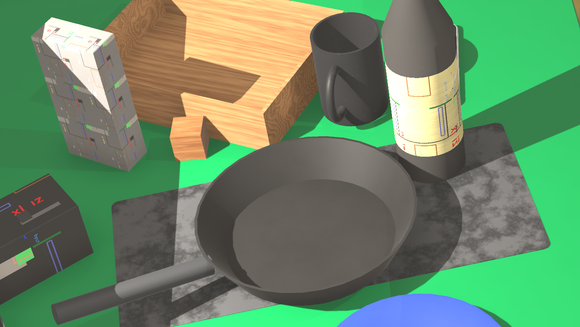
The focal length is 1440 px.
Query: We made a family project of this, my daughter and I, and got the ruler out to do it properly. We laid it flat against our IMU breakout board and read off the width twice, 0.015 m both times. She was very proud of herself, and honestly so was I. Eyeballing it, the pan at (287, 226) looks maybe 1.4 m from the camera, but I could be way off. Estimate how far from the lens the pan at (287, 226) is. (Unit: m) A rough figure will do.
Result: Approximately 1.6 m
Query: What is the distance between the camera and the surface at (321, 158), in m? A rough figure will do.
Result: Approximately 1.6 m
